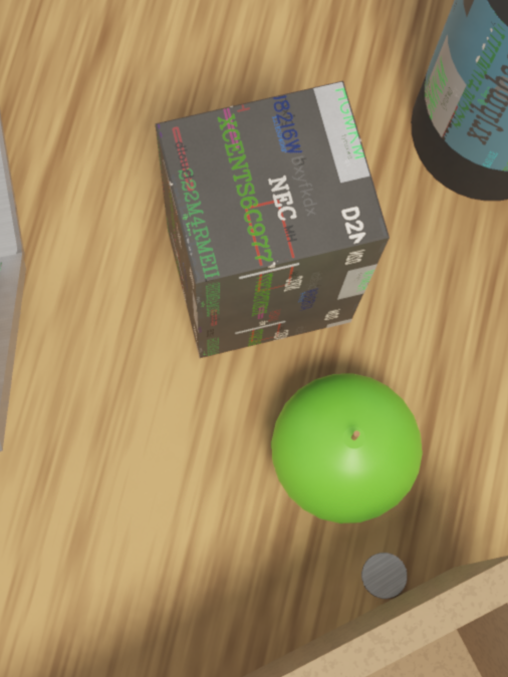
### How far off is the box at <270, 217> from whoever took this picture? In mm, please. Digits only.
437

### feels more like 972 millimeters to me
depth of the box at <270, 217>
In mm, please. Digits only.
437

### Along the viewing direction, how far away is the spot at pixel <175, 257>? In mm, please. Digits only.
554

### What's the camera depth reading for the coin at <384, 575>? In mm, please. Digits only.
534

